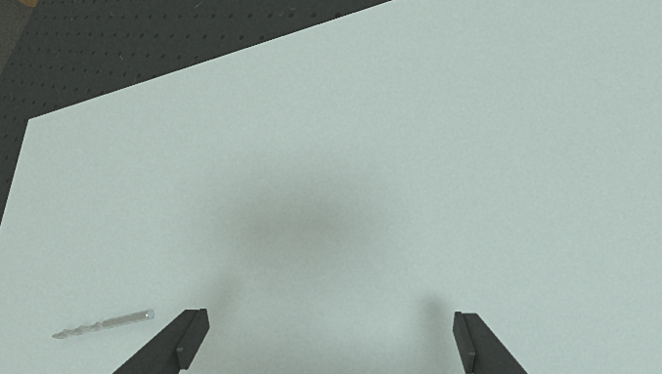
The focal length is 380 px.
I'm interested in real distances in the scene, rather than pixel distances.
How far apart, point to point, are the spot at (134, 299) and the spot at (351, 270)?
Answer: 0.126m
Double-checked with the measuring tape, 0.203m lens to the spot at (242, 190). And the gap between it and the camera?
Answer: 0.203m
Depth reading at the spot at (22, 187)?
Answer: 0.291m
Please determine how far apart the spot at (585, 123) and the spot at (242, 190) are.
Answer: 0.159m
